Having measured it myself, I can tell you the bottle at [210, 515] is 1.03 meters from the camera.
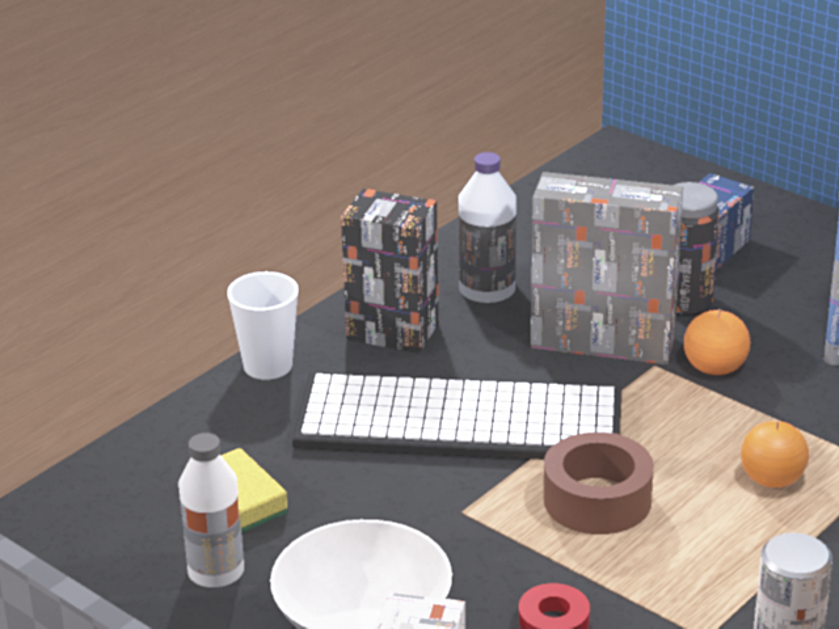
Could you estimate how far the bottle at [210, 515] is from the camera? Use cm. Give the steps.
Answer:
Distance ≈ 103.0 cm (as stated)
So the depth is 103.0 cm.
